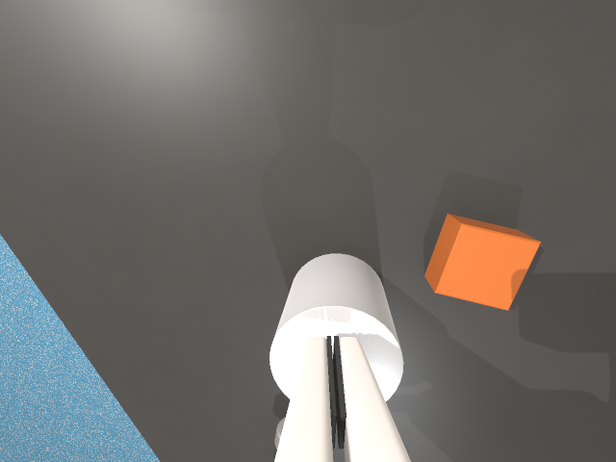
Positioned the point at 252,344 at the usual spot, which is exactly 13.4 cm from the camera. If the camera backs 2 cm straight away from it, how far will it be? That would be 15.4 cm.
